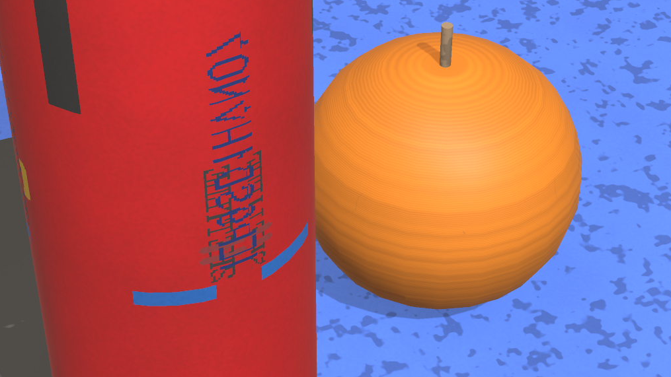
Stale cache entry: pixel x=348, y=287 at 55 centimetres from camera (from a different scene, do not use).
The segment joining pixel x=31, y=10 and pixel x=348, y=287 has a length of 15.3 centimetres.
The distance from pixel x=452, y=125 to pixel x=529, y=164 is 1.9 centimetres.
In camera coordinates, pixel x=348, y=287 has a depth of 37.1 centimetres.
